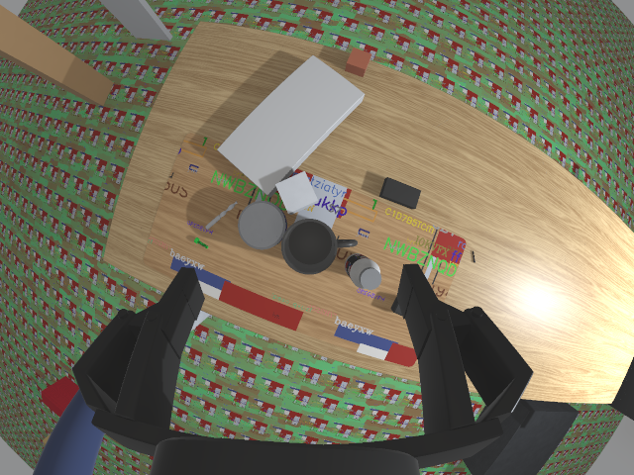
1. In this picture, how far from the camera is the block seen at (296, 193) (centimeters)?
46.3 centimetres.
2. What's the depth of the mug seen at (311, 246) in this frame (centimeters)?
51.6 centimetres.
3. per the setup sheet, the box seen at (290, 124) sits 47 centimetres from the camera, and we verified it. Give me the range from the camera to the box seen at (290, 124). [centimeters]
47 centimetres.
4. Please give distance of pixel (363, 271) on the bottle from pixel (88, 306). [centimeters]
191.6 centimetres.
